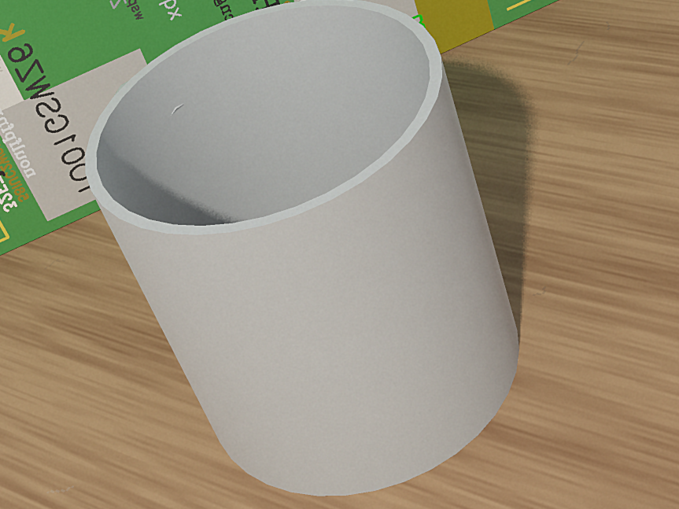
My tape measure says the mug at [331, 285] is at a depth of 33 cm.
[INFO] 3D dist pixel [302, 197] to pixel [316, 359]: 9 cm
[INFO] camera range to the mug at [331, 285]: 33 cm
